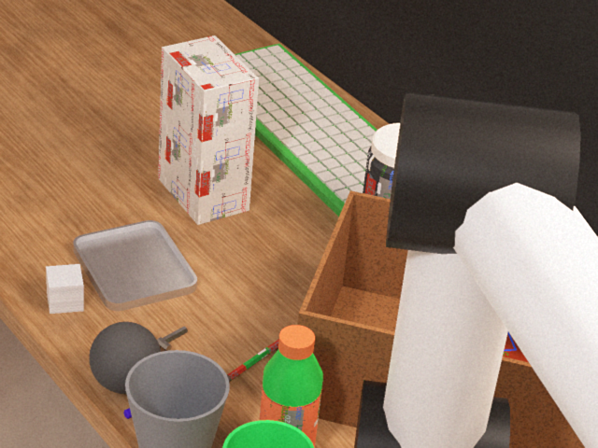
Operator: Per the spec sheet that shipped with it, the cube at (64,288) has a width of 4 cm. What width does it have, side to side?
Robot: 4 cm
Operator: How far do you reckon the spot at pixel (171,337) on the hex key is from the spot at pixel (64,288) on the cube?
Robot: about 13 cm
